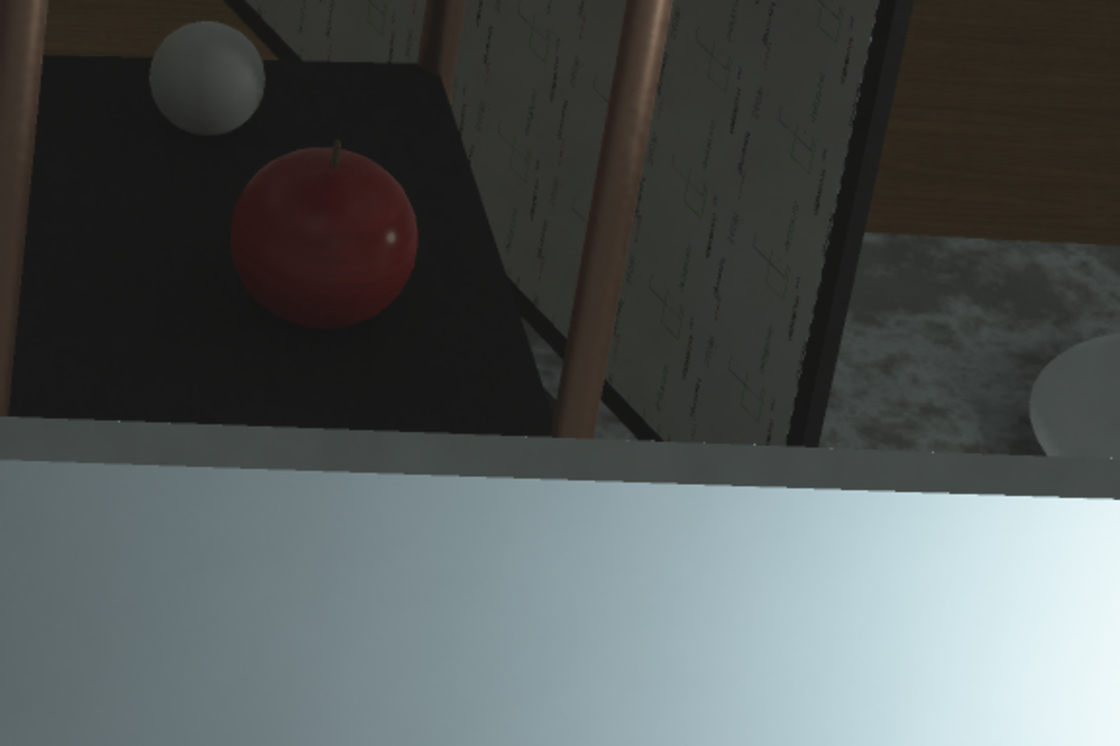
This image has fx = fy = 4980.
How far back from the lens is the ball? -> 173 cm from the camera.
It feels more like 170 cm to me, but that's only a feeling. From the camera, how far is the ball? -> Estimated at 173 cm.
